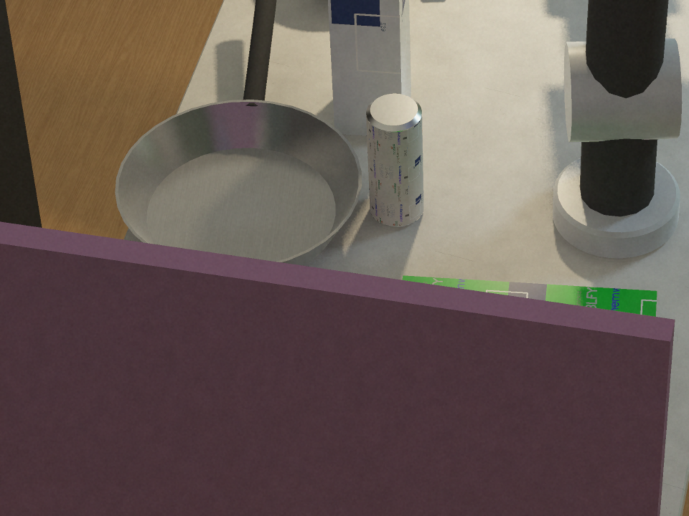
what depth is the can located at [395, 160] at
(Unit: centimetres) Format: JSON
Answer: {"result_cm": 253}
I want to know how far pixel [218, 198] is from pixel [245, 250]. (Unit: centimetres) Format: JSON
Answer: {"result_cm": 8}
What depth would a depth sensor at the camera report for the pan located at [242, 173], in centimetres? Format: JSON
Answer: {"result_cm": 265}
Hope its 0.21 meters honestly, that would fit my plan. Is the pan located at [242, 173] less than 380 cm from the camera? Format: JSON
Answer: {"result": true}
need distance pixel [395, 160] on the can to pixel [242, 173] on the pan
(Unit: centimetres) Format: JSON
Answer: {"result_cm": 20}
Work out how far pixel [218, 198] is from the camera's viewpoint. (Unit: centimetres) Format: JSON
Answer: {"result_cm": 263}
